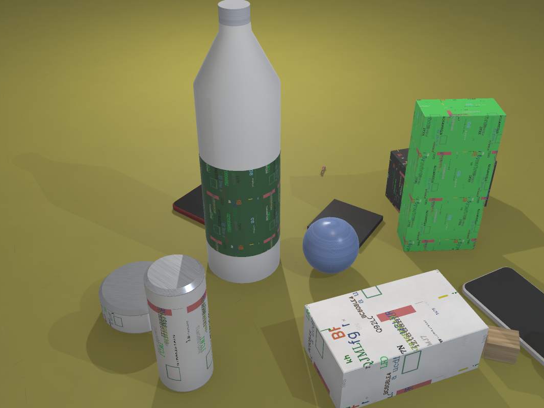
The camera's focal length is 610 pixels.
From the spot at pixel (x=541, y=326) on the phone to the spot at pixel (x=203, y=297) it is 367 mm.
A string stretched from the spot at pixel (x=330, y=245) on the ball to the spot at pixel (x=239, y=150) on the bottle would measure 159 mm.
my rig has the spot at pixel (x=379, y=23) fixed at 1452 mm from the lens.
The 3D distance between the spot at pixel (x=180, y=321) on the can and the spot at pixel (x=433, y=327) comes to 237 mm.
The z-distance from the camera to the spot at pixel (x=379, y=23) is 1452 mm.
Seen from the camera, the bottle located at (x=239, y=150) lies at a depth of 609 mm.
